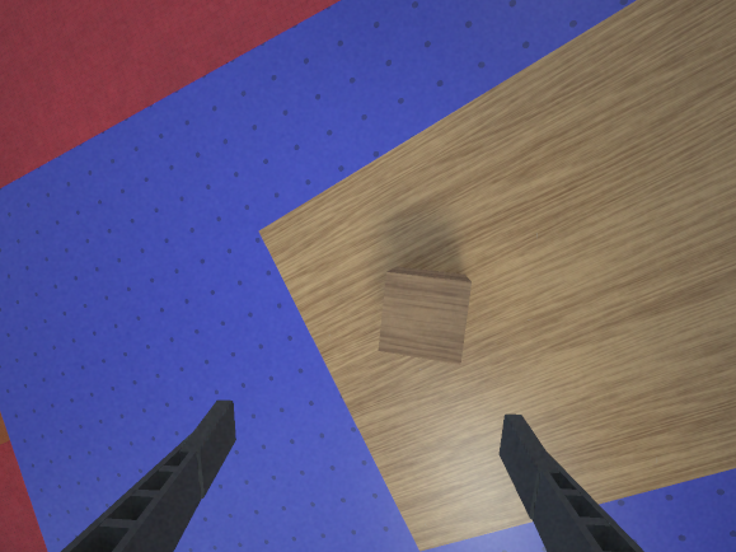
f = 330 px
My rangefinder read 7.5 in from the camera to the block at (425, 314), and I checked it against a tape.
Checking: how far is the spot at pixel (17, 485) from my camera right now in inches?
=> 42.8 in
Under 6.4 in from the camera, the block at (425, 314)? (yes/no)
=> no
